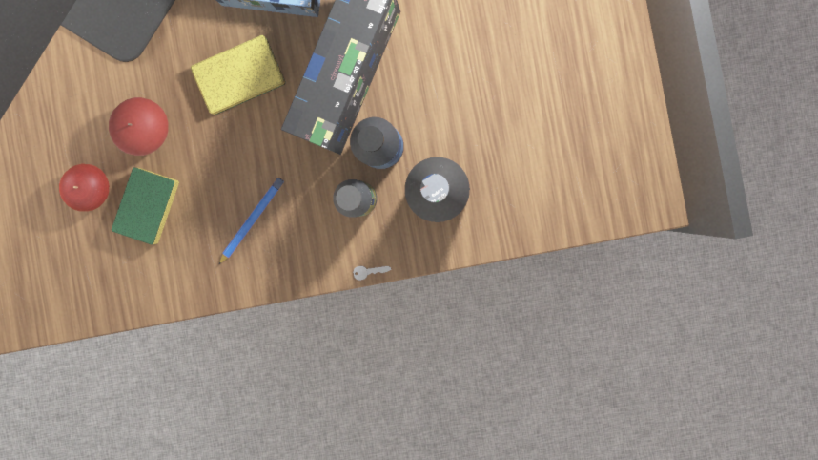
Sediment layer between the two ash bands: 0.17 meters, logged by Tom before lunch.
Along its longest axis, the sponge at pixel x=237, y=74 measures 0.11 meters.
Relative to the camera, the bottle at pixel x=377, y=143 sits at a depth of 1.35 meters.
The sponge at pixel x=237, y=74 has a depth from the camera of 1.51 meters.
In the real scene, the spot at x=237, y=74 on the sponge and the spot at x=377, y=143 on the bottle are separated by 0.27 meters, point to point.
